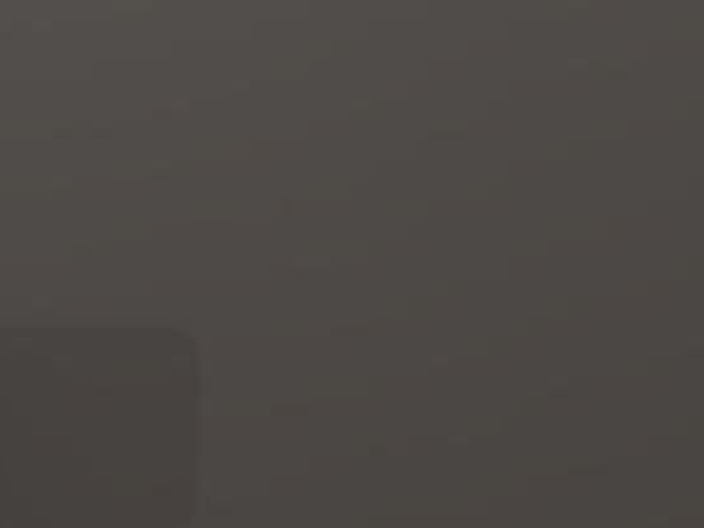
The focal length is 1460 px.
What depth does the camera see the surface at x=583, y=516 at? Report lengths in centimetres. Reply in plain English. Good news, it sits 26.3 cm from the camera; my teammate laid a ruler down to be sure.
The depth is 26.3 cm.
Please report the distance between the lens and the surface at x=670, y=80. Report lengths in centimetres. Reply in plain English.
The camera is 23.2 cm from the surface at x=670, y=80.
